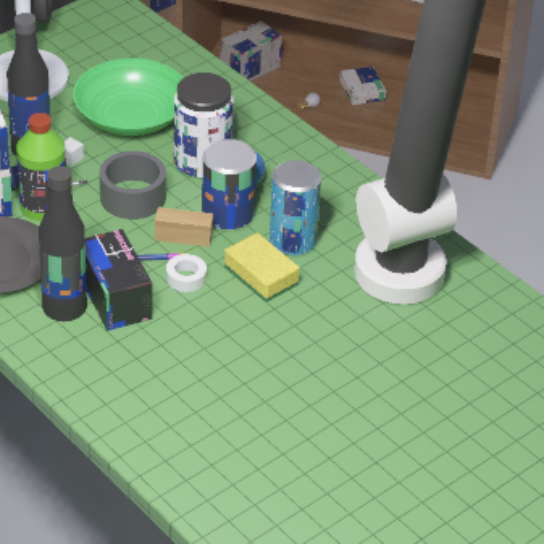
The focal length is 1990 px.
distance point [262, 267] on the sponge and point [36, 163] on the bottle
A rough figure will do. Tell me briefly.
Around 1 foot.
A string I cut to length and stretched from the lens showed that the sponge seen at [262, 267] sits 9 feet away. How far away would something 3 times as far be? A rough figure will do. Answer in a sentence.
That comes to 27 feet.
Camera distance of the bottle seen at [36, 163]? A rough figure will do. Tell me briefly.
9 feet from the camera.
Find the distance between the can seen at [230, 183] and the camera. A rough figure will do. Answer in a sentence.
The depth is 9 feet.
